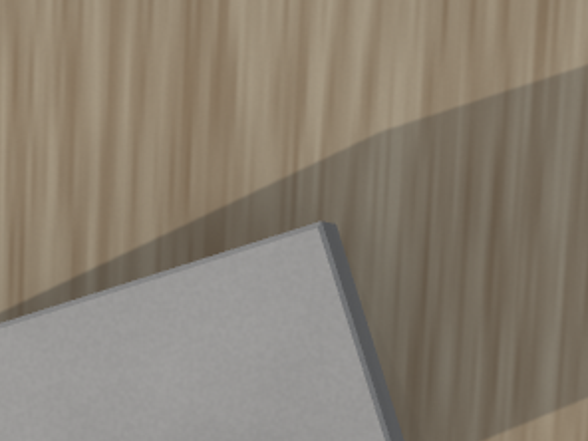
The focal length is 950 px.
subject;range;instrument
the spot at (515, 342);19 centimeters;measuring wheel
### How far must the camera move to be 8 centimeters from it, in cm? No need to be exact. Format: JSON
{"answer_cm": 11}

